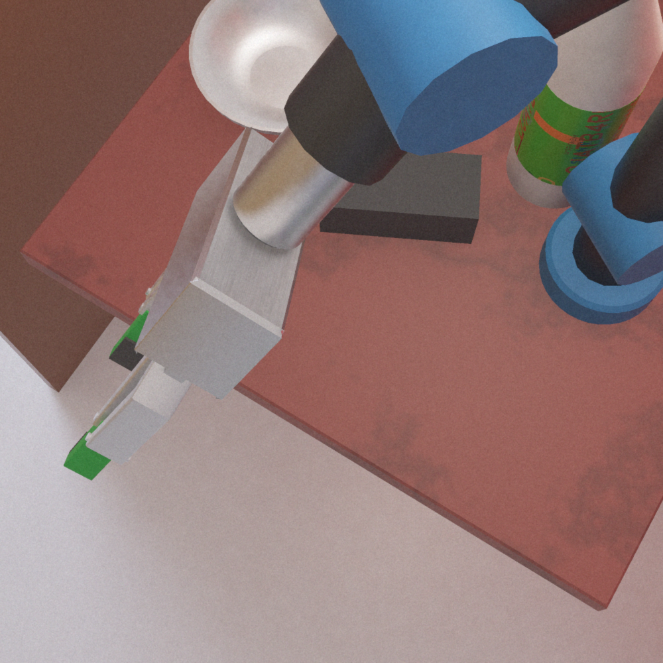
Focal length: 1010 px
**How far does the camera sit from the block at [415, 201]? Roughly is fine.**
79 centimeters

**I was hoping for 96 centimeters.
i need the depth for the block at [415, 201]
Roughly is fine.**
79 centimeters

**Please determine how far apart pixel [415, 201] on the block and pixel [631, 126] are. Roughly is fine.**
22 centimeters

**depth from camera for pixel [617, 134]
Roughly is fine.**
74 centimeters

